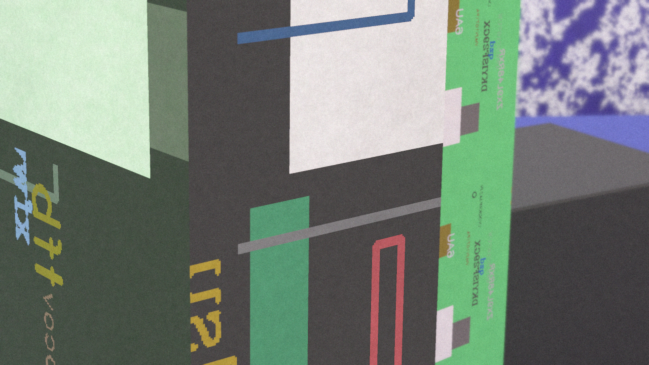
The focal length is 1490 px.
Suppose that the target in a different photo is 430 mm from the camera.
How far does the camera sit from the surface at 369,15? 251 mm.
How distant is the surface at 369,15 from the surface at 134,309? 64 mm.
